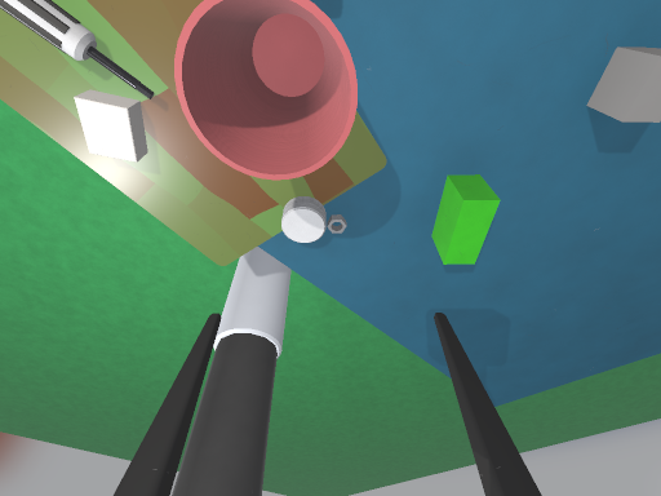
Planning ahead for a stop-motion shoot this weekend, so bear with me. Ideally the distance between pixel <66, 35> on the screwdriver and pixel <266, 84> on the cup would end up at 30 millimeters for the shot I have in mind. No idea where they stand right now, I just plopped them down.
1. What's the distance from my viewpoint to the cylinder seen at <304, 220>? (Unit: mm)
277
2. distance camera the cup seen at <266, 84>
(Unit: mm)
222
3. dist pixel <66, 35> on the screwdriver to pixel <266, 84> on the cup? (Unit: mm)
120
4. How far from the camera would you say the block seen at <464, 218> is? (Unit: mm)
253
